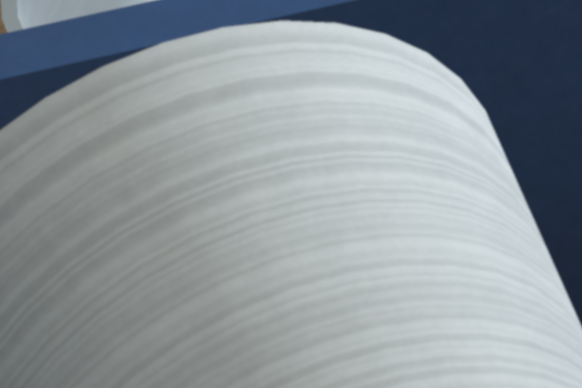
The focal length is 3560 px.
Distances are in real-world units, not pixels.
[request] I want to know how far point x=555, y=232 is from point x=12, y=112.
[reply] 100 mm
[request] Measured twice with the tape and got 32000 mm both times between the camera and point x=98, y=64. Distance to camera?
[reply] That 32000 mm doesn't fit this picture. I'd estimate 517 mm.
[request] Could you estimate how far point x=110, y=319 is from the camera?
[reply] 418 mm
